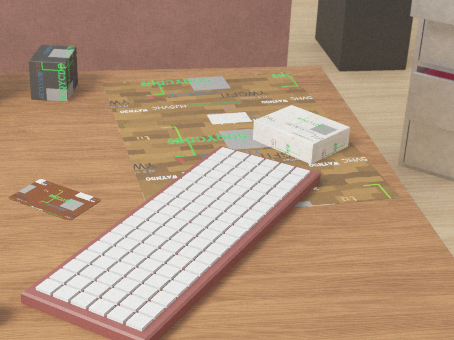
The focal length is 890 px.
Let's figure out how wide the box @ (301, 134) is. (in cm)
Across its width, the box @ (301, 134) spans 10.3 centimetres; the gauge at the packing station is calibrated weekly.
10.3 centimetres
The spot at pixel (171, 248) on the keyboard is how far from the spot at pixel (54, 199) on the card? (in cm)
17 centimetres
